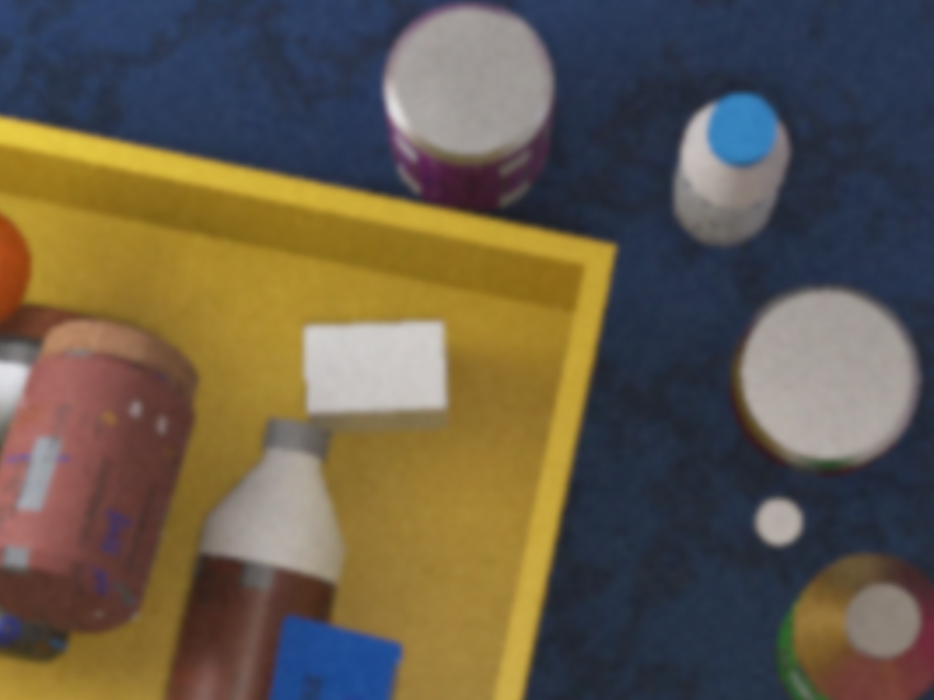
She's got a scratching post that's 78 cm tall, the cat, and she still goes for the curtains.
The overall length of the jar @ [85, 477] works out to 13 cm.
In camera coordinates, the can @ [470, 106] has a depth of 166 cm.
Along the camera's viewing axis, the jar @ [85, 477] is 158 cm out.
